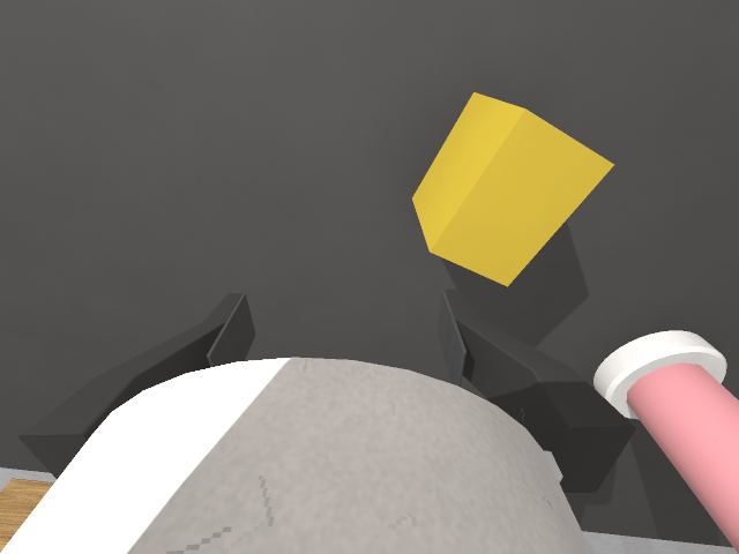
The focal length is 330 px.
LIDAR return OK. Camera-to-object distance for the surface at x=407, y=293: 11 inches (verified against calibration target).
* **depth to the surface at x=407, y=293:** 11 inches
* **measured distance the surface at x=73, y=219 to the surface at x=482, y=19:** 11.7 inches
